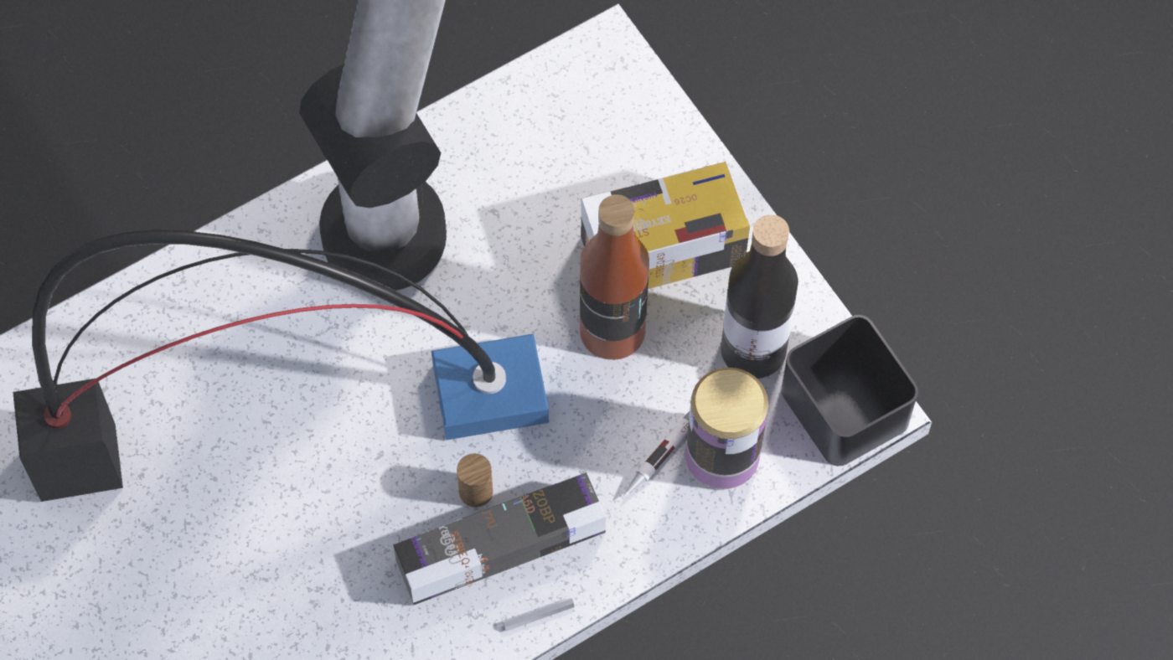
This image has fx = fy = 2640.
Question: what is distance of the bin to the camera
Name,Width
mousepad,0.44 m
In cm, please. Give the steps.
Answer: Actual span ~ 10.3 cm
Edge pixels: (800, 422), (896, 357)
Span in pixels = sqrt((896 - 800)**2 + (422 - 357)**2) = 116 px
Depth = focal length * actual span / span in pixels = 2640 * 10.3 / 116 = 234.4 cm
